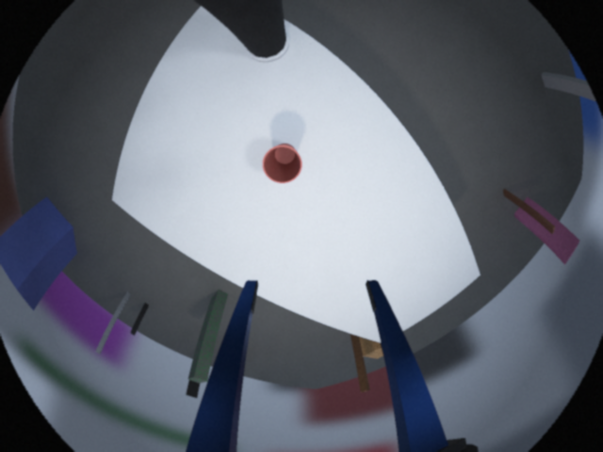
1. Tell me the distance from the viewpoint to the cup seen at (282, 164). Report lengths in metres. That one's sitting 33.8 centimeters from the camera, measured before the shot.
0.338 m
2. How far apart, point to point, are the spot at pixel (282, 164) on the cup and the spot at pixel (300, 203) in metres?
0.089 m
